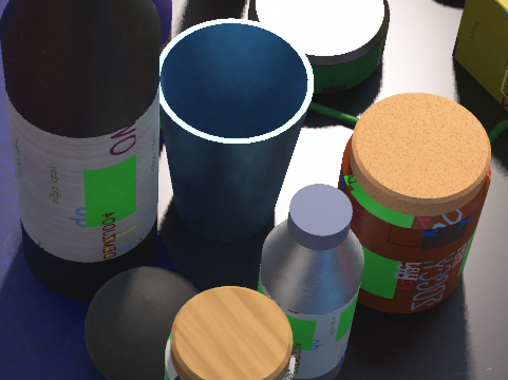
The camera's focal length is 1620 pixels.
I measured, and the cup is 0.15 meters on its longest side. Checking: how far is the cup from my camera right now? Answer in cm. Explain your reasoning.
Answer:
True size ≈ 15.0 cm (from the question)
Edge pixels: (236, 19), (236, 240)
Size in pixels = 240 - 19 = 221 px
Distance from the camera = focal length * true size / size in pixels = 1620 * 15.0 / 221 = 110.0 cm
